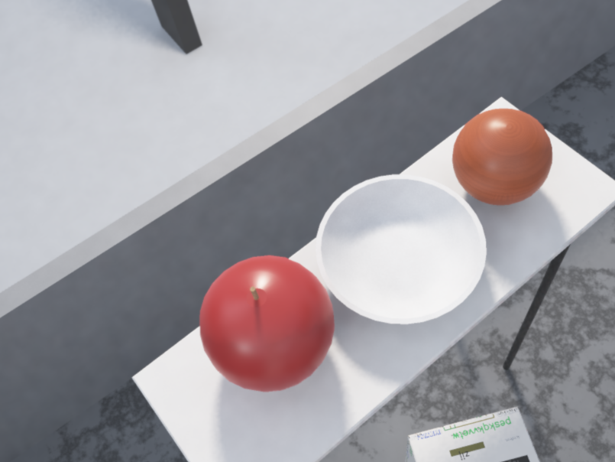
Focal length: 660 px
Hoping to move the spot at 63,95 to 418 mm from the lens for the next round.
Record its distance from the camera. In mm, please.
Approximately 1991 mm
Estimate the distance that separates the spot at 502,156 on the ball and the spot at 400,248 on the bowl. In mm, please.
Approximately 79 mm
